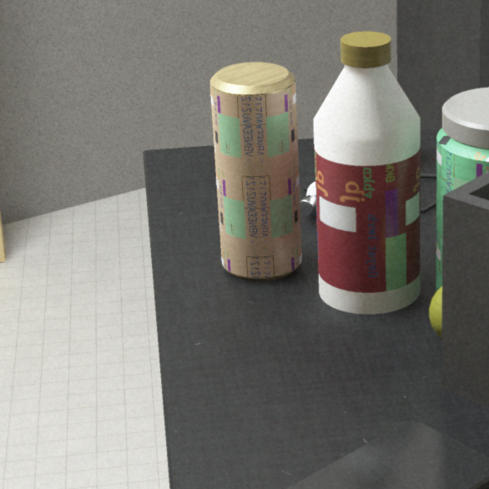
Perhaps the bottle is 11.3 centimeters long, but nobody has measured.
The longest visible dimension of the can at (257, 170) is 13.9 centimeters.
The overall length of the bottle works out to 17.4 centimeters.
